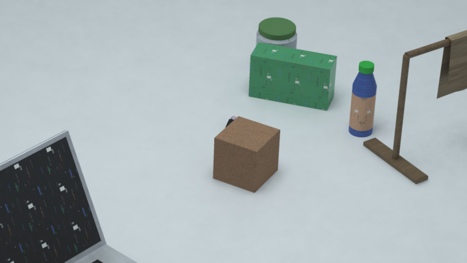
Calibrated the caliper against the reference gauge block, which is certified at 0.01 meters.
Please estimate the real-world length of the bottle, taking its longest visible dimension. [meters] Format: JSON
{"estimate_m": 0.16}
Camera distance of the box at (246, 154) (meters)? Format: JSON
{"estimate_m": 2.85}
